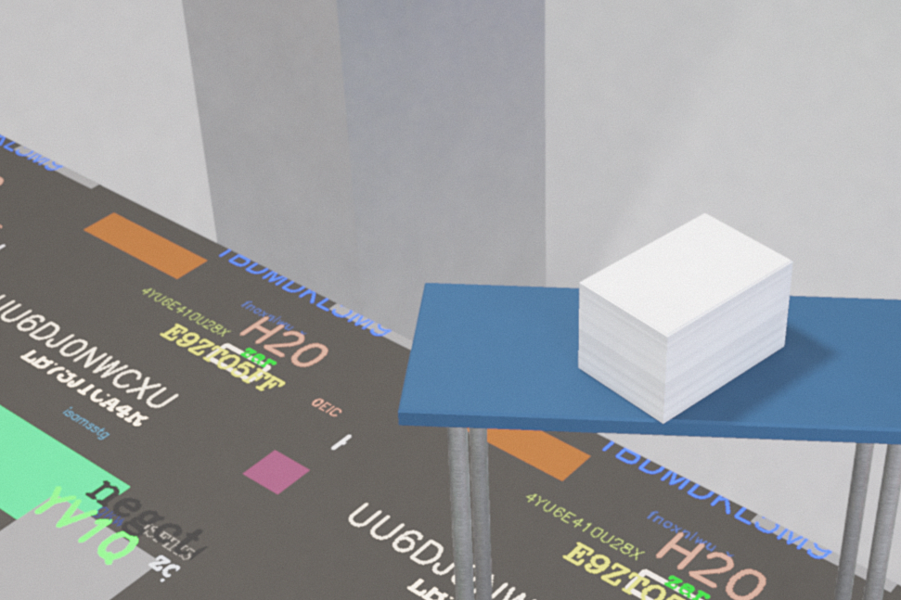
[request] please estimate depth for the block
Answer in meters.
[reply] 0.588
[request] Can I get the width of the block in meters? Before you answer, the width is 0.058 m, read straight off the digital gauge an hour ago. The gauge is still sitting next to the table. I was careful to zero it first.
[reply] 0.058
